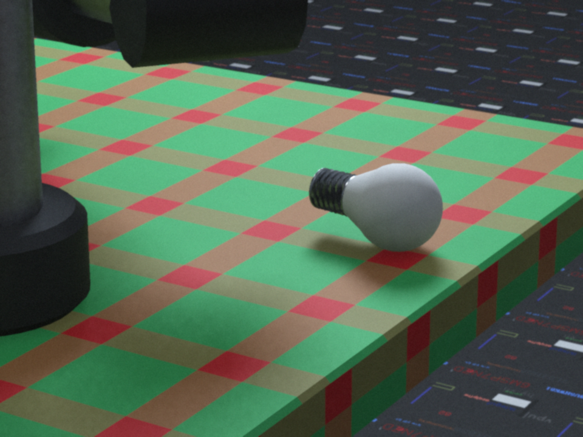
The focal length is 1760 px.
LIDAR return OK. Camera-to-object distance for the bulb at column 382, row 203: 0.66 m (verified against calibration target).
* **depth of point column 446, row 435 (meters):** 2.16
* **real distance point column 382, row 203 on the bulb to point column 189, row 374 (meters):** 0.12
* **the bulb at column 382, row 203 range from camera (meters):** 0.66
